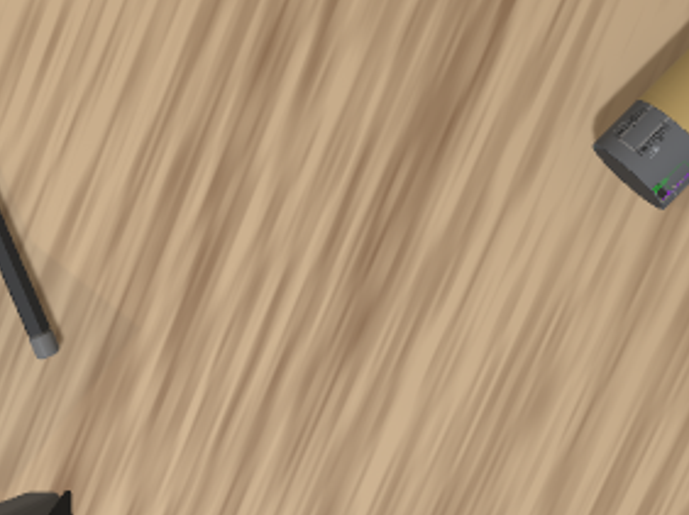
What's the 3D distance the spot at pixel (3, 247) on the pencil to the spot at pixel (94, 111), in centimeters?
~6 cm.
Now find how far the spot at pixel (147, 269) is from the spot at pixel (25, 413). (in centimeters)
~7.4 cm.
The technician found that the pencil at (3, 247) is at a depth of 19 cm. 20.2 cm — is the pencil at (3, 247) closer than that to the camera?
Yes.
